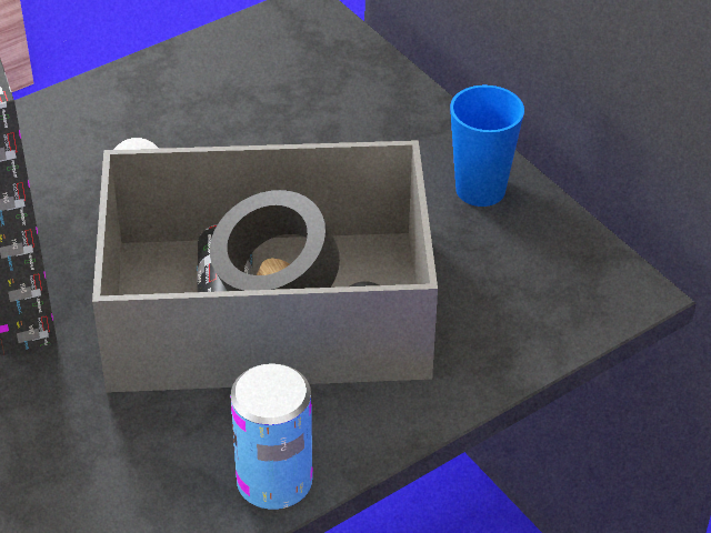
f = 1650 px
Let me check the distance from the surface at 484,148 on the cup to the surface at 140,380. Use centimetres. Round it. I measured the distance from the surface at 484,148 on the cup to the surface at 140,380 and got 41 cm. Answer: 41 cm
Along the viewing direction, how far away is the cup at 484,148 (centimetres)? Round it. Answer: 163 cm
